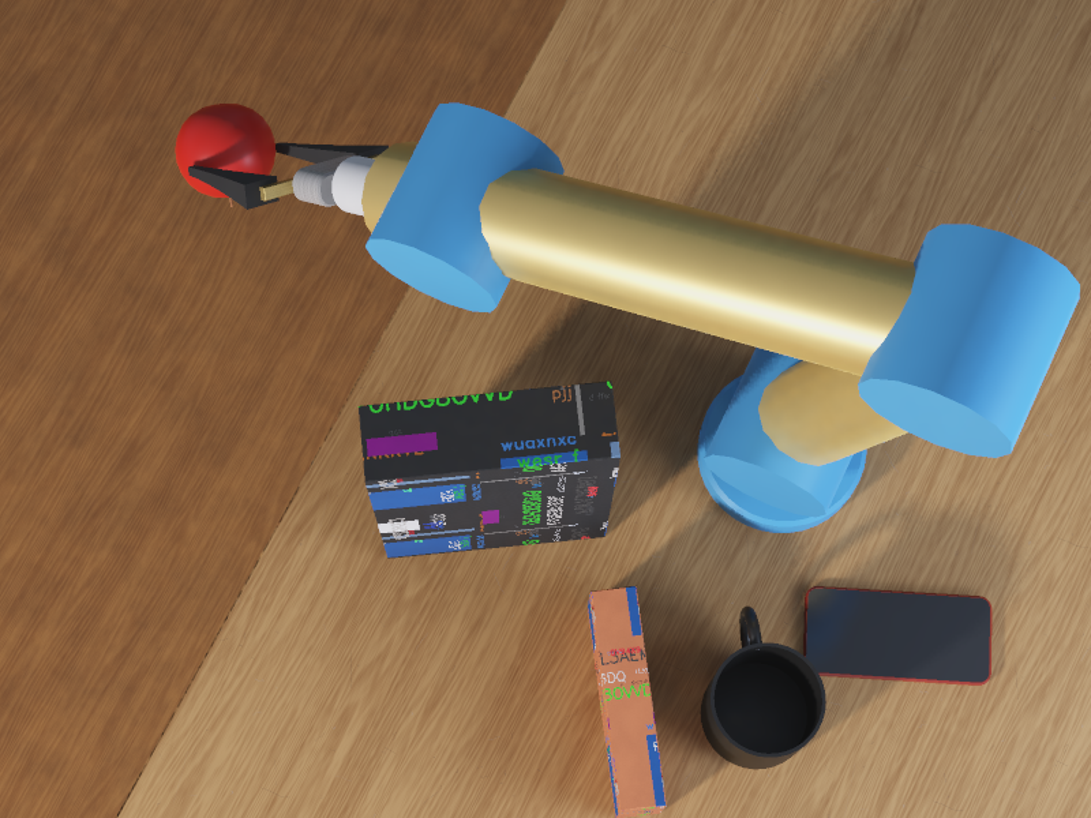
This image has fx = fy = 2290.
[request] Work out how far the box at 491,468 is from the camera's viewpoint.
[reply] 1.65 m.
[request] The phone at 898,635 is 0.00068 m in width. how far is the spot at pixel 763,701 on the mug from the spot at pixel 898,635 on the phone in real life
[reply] 0.13 m.
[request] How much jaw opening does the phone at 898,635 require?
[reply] It looks closer to 0.07 m, so I'd double-check that 0.00068 m.
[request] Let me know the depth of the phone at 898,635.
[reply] 1.9 m.
